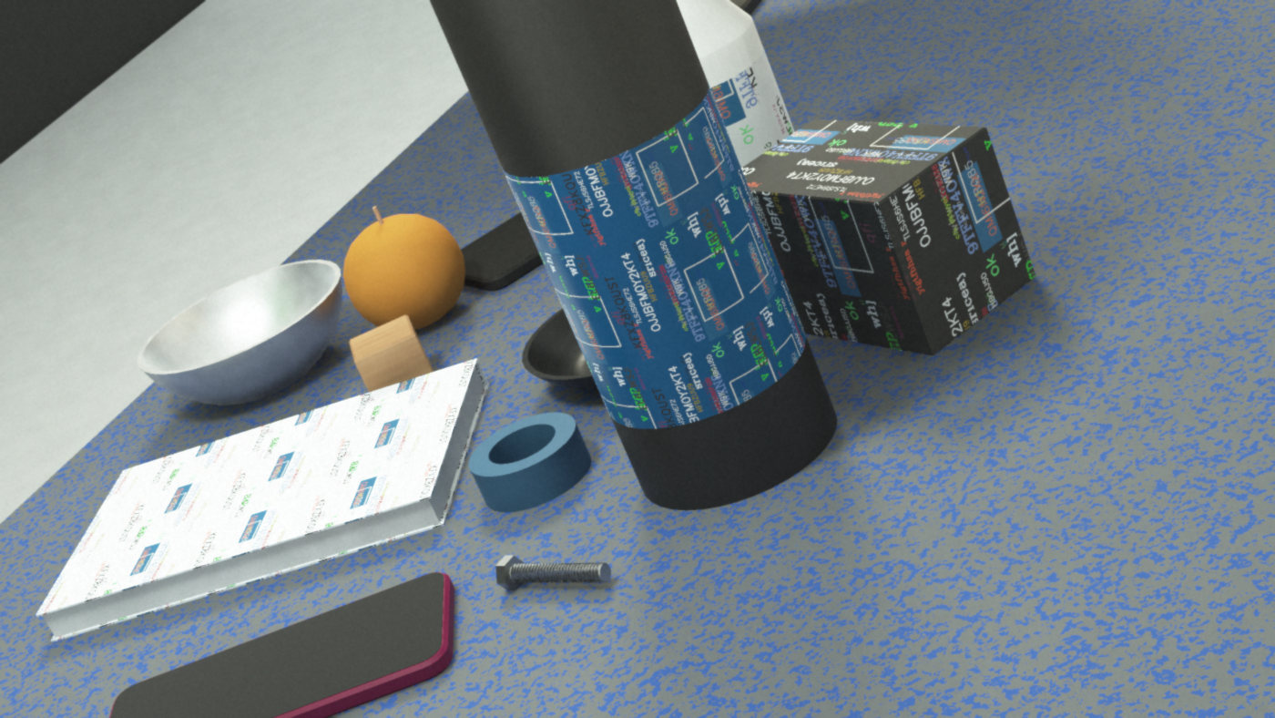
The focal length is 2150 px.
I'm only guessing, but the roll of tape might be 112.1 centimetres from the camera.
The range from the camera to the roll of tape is 93.1 centimetres.
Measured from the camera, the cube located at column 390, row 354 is 108.2 centimetres away.
